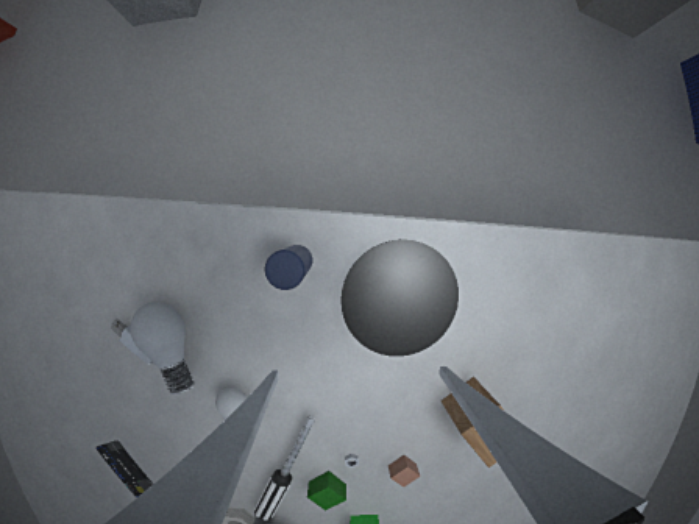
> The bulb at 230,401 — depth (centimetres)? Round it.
roughly 25 centimetres
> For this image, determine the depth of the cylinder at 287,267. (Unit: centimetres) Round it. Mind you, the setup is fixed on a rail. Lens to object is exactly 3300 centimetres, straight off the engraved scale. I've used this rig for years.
I think there's been a mix-up: it looks like 20 centimetres, not 3300 centimetres.
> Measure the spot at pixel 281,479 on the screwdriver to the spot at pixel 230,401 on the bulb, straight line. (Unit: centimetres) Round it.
roughly 10 centimetres
